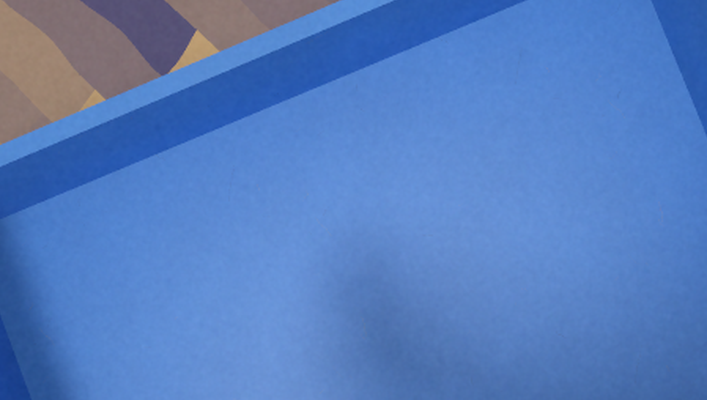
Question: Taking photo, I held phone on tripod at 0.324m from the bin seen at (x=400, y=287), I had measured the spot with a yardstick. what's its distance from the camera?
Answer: 0.324m

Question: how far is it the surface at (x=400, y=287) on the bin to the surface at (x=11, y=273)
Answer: About 0.154m

